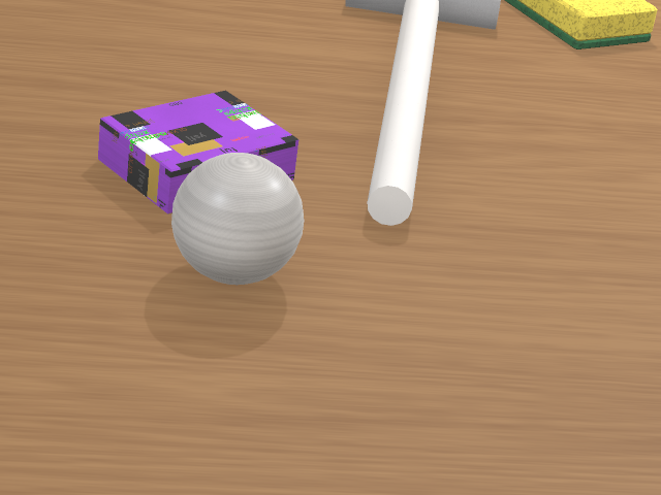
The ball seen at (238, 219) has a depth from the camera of 78 cm.
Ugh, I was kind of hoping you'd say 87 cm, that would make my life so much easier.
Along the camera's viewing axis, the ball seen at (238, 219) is 78 cm out.
